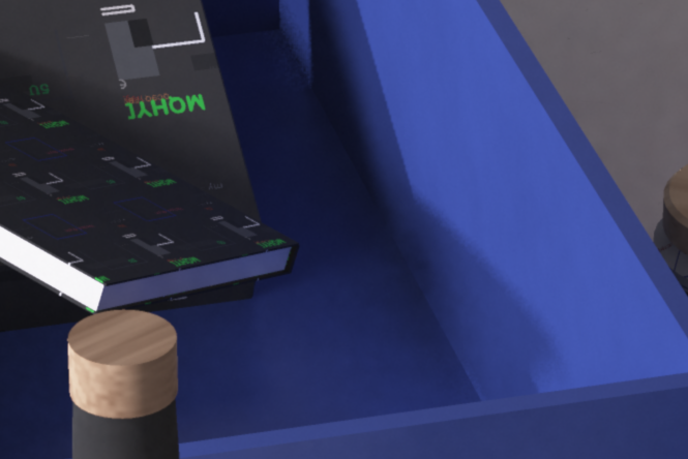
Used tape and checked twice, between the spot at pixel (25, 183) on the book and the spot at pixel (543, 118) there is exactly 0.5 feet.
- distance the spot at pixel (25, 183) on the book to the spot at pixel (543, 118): 0.5 feet.
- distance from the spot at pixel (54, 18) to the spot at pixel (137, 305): 0.5 feet.
